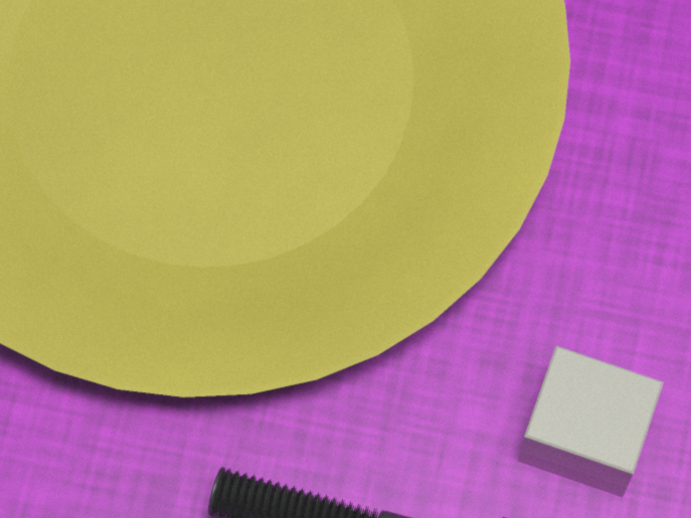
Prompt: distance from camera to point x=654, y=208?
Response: Around 71.1 cm.

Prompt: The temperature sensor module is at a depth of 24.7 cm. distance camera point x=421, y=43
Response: It's 72.7 cm away.

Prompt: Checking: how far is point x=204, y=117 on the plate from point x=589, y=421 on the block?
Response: Somewhere around 16.6 cm.

